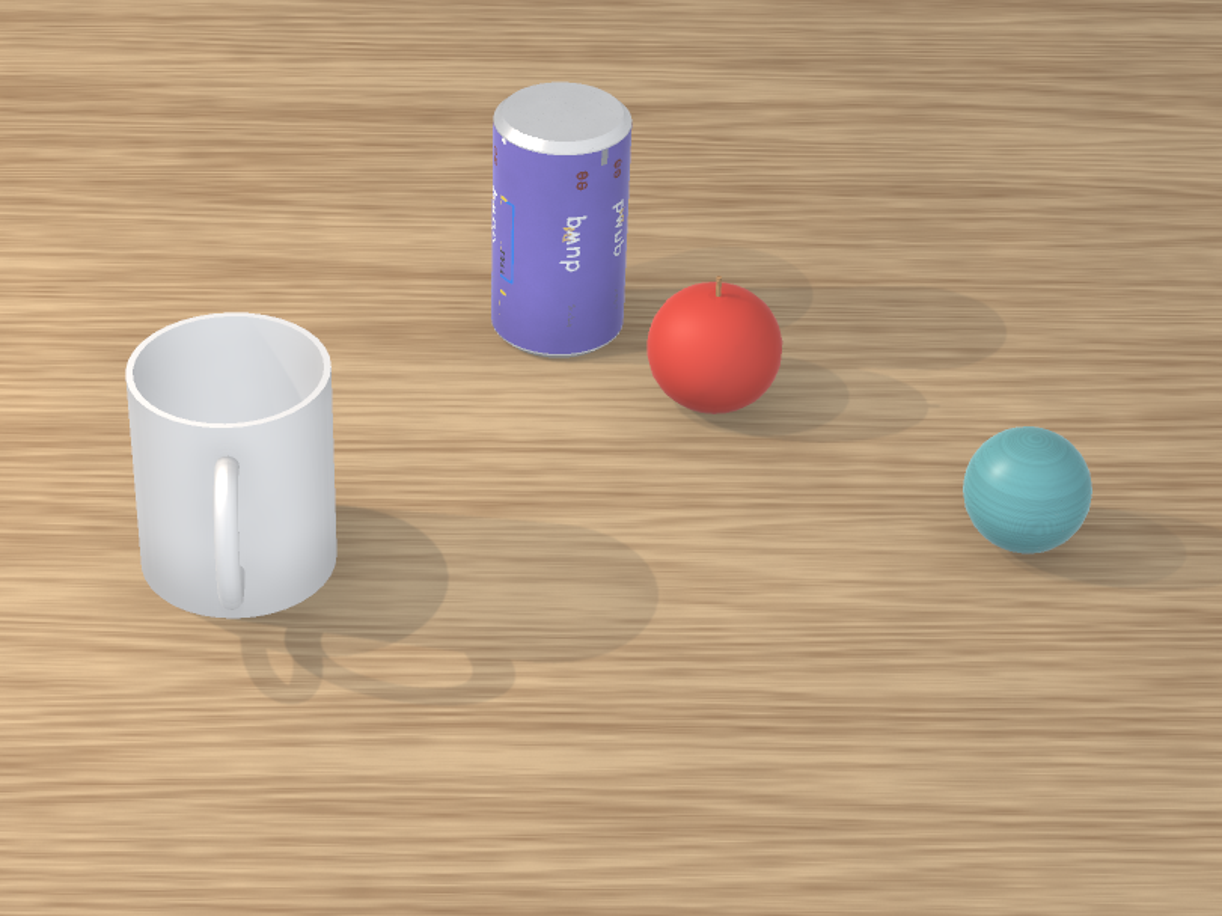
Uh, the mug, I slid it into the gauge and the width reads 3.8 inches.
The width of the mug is 3.8 inches.
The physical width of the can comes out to 2.9 inches.
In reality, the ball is 2.5 inches wide.
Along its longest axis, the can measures 6 inches.
